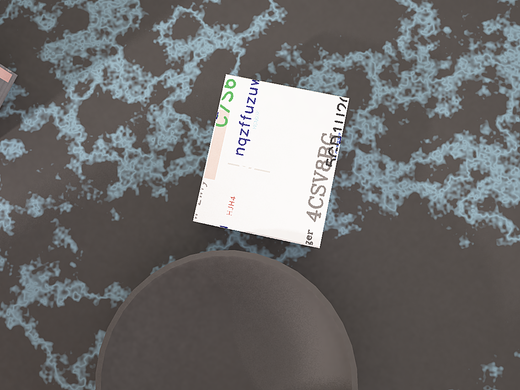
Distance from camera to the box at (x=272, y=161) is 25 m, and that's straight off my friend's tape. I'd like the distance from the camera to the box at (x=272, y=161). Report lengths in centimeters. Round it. About 25 cm, going by the photo. Is 25 m a typo?
